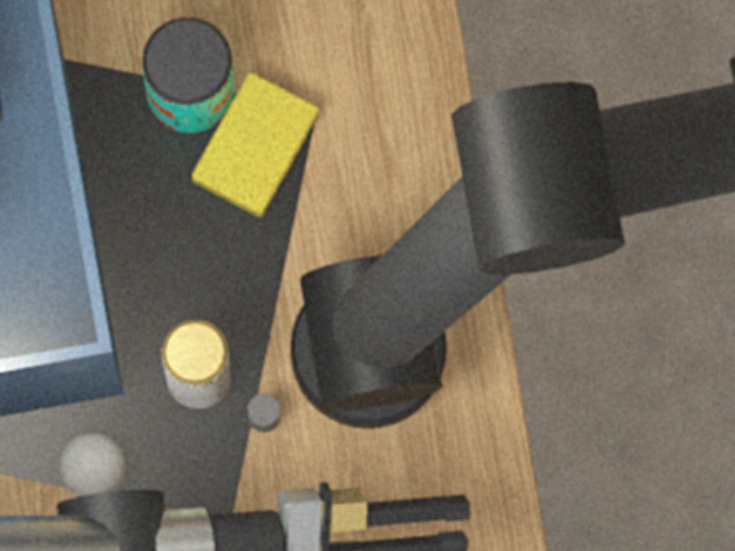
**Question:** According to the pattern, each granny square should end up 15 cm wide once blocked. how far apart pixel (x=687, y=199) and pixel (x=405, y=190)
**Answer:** ~60 cm

